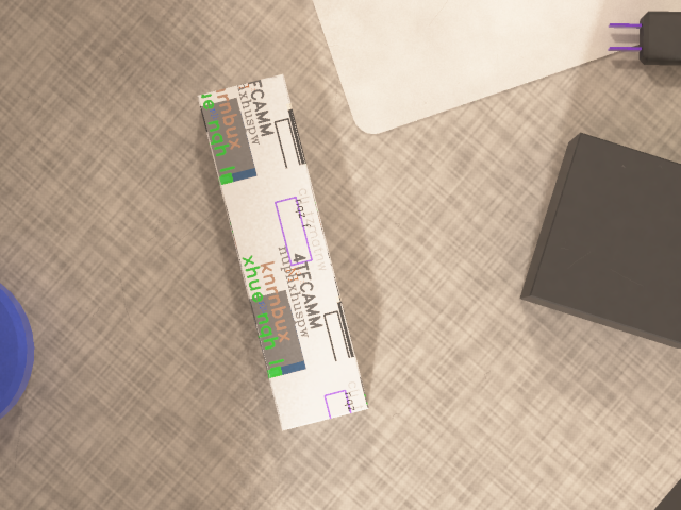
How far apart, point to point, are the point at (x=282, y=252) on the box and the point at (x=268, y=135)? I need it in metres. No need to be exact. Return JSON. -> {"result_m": 0.06}
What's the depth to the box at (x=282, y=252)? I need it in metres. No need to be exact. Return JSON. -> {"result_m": 1.08}
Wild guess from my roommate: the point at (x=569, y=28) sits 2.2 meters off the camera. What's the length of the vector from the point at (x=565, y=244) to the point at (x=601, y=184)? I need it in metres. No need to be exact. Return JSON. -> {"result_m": 0.04}
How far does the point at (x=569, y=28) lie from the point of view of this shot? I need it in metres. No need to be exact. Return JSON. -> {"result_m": 1.12}
